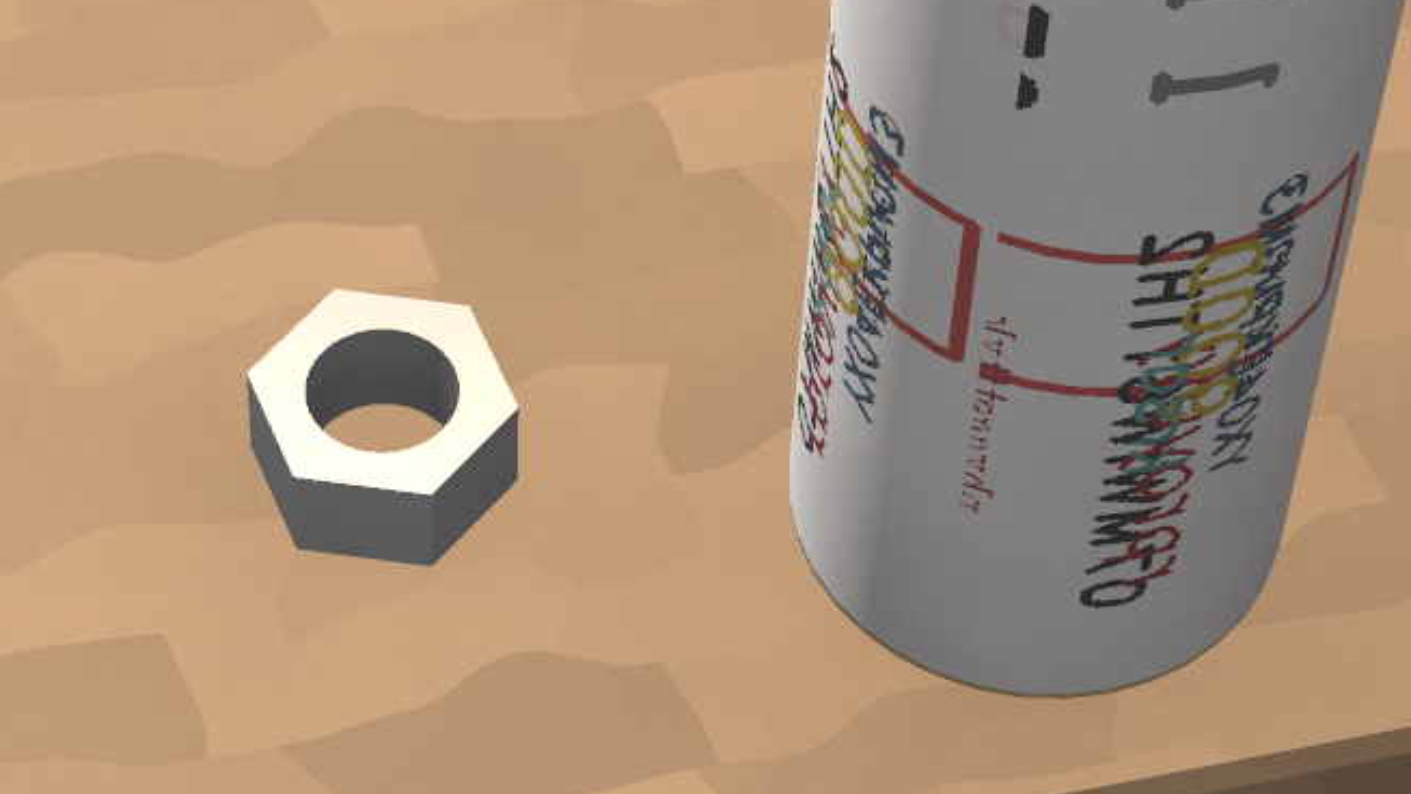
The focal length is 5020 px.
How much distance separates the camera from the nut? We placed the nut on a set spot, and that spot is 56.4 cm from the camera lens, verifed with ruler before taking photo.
56.4 cm
